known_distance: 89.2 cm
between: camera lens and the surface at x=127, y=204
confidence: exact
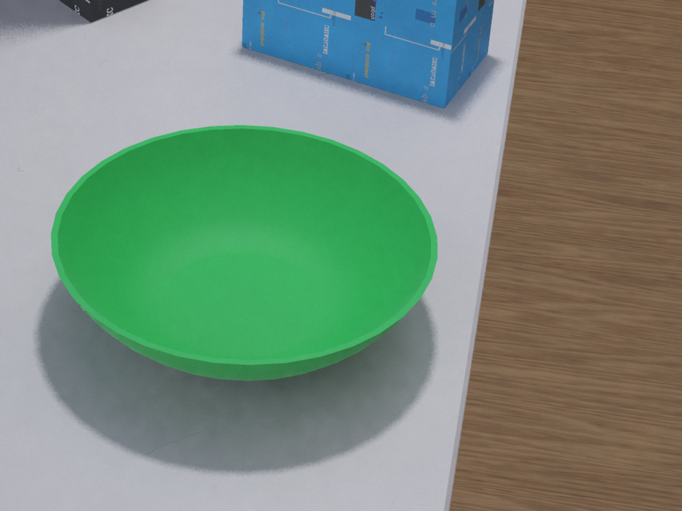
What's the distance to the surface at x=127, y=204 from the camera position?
89.2 cm
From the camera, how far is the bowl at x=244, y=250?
About 90.3 cm
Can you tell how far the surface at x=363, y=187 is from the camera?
About 90 cm
